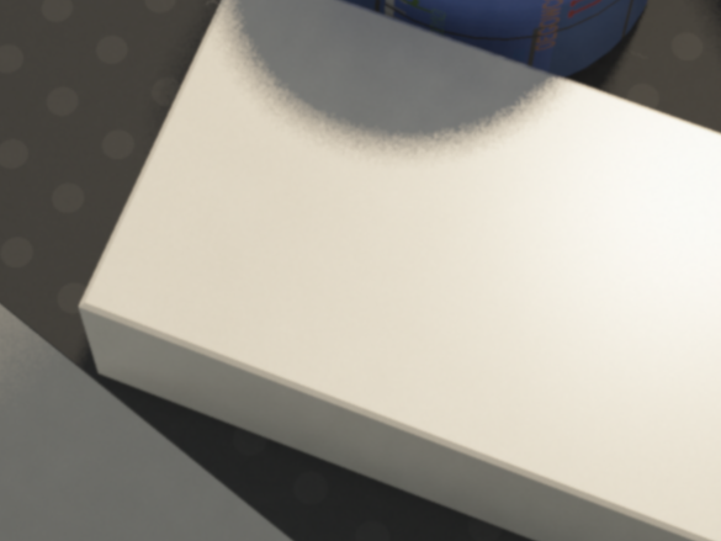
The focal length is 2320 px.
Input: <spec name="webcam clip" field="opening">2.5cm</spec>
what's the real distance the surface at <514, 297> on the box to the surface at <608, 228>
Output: 1.9cm
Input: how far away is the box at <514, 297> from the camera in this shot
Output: 35.4cm
